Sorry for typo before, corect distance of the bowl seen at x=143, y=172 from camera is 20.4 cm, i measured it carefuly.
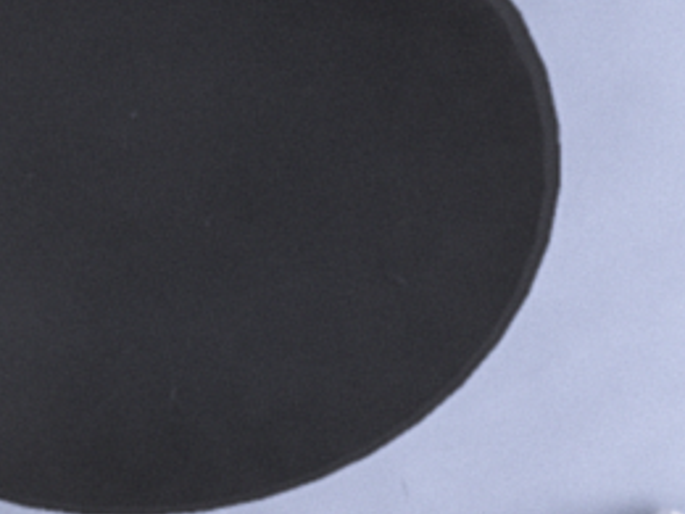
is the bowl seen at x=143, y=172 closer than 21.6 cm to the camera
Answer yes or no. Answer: yes
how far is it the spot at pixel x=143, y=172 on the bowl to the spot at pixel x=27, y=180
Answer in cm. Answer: 2 cm
